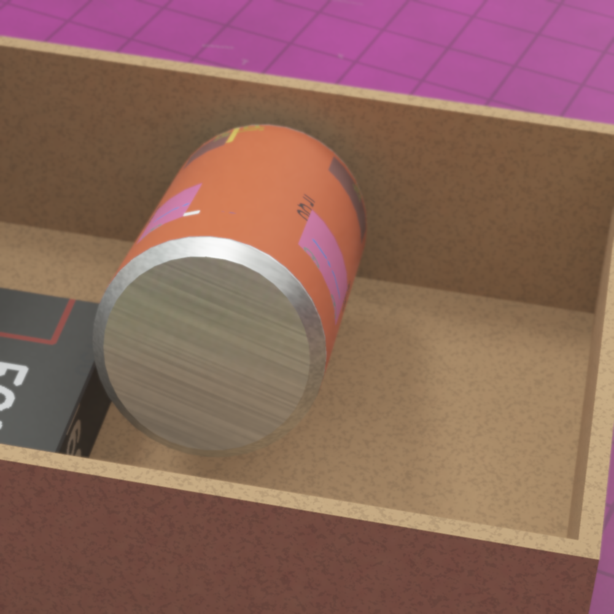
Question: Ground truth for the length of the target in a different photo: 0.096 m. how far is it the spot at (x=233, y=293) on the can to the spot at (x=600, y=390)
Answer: My estimate is 0.103 m.

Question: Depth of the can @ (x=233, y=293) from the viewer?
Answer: That's 0.578 m.

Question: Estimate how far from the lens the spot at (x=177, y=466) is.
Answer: Close to 0.646 m.

